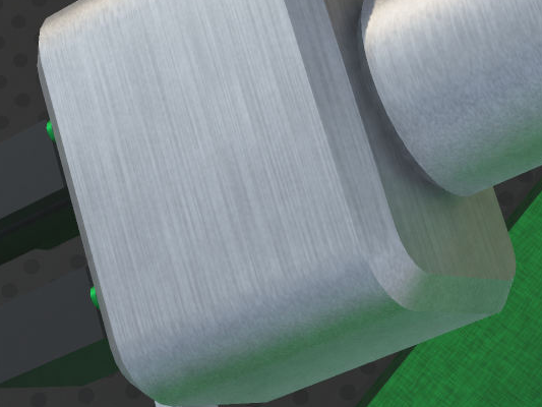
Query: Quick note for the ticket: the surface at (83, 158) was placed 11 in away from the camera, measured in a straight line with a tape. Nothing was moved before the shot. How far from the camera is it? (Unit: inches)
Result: 11 in
